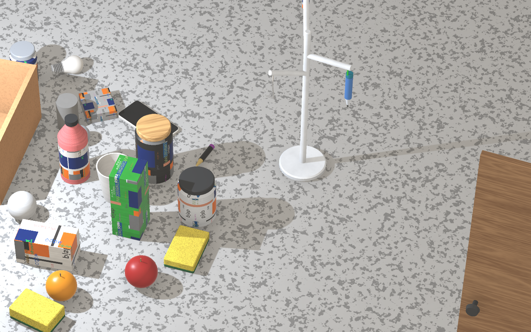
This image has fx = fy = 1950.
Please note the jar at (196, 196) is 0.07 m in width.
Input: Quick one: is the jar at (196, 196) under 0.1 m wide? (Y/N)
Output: Y
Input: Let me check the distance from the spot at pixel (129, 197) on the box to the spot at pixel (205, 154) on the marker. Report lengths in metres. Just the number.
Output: 0.27
